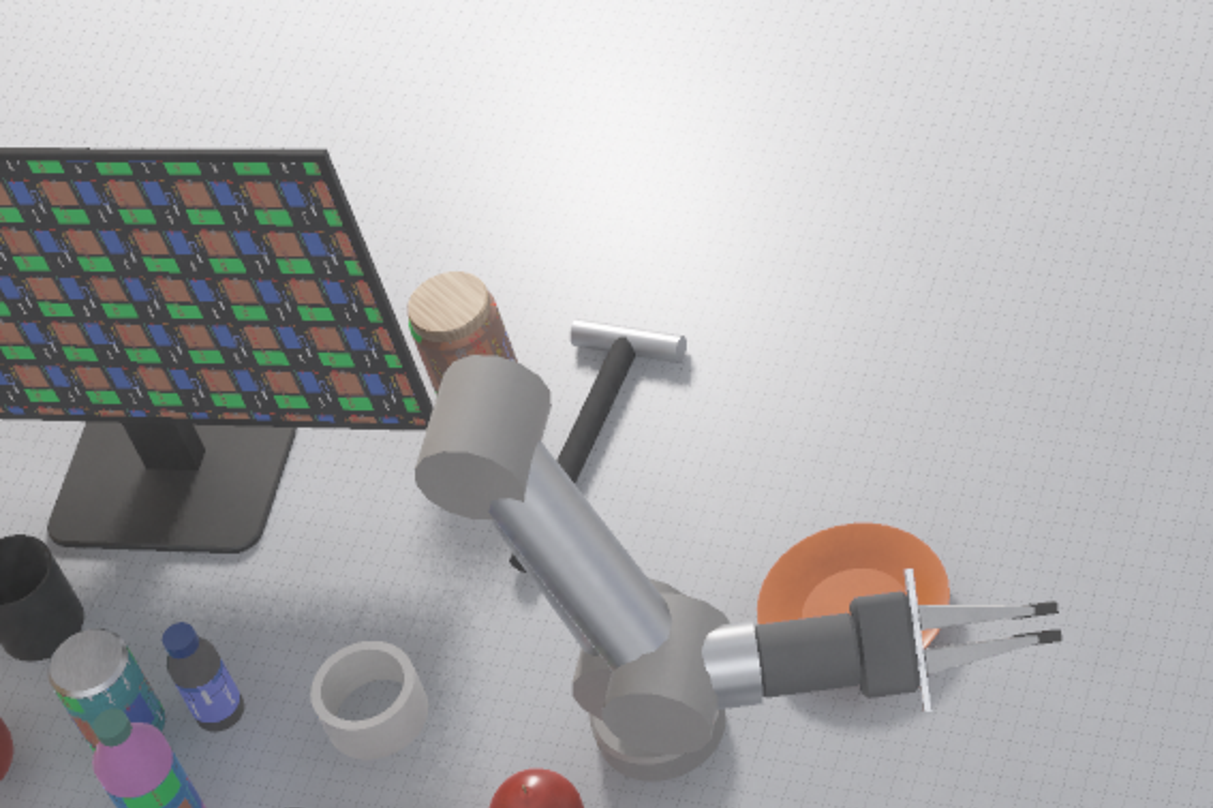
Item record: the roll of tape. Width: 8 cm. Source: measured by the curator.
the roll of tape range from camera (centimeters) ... 247
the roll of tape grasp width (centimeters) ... 8
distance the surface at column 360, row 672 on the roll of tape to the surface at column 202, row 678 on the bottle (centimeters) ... 12
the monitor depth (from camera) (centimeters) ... 247
